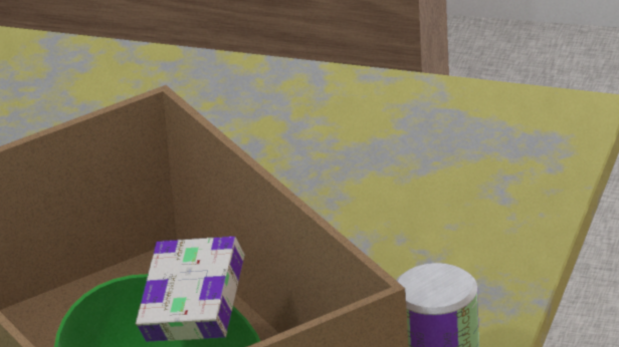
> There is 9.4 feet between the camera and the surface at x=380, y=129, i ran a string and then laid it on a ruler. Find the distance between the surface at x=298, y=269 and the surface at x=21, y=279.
around 0.8 feet
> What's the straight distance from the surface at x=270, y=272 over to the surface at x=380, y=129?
around 1 foot
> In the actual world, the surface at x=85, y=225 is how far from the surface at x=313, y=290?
around 0.7 feet
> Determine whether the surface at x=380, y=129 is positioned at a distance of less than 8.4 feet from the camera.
no
